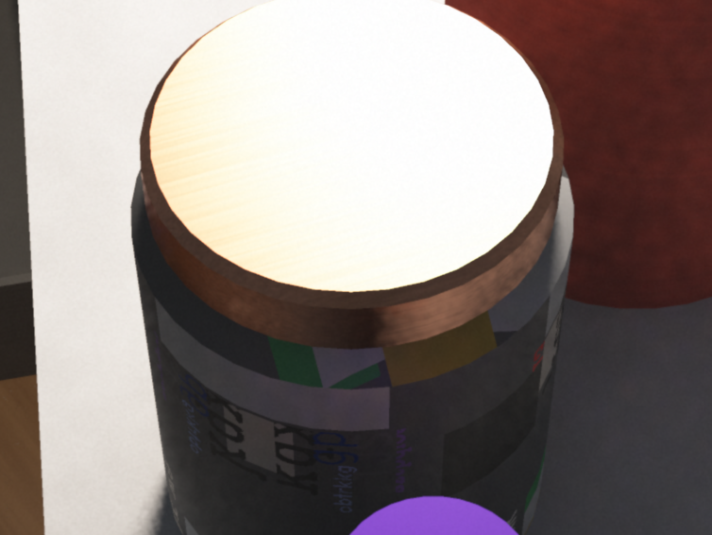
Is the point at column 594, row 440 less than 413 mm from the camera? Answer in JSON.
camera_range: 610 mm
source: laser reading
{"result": false}

